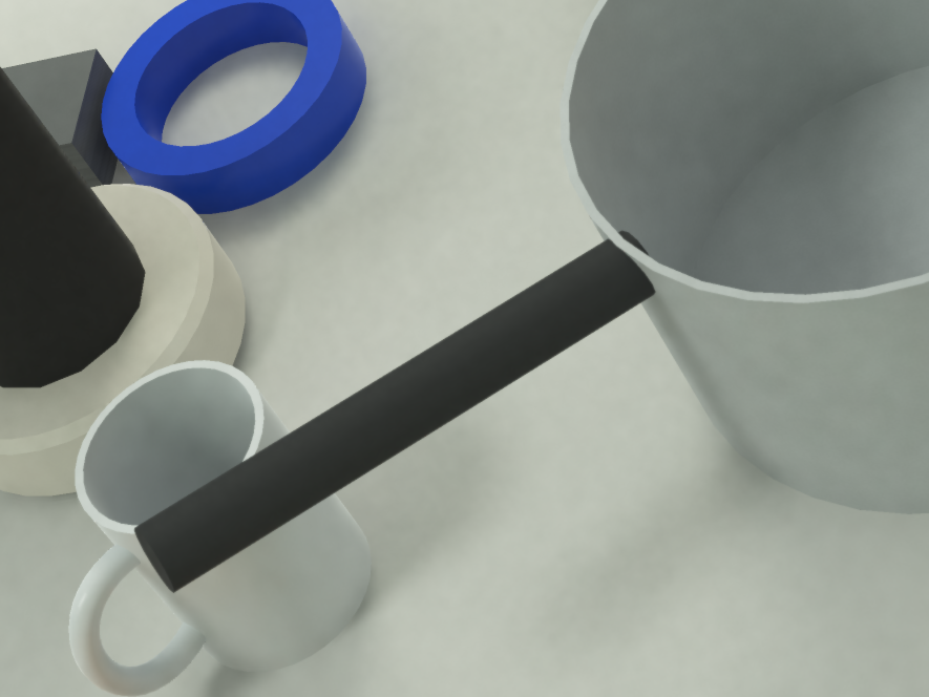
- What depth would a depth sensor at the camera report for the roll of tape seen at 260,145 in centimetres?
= 104.9
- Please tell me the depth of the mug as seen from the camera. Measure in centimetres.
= 88.6
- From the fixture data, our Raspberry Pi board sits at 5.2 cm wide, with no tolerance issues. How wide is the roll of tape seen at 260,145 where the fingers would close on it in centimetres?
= 10.4
